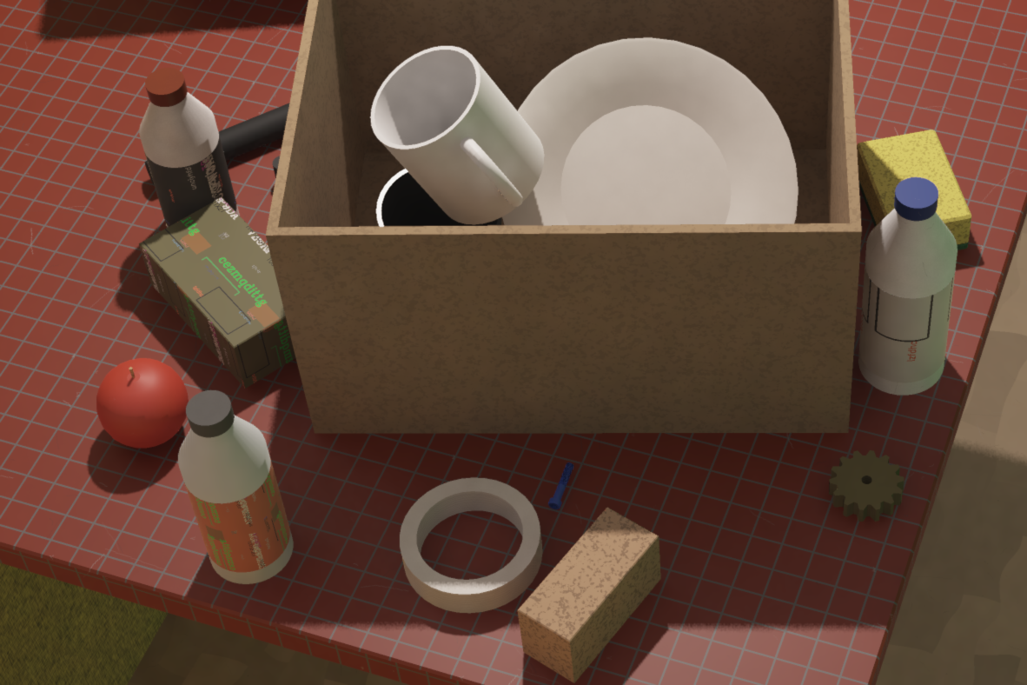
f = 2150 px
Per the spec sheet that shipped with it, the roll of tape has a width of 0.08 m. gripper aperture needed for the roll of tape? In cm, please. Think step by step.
Real size = 8.0 cm (as stated)
Answer: 8.0 cm
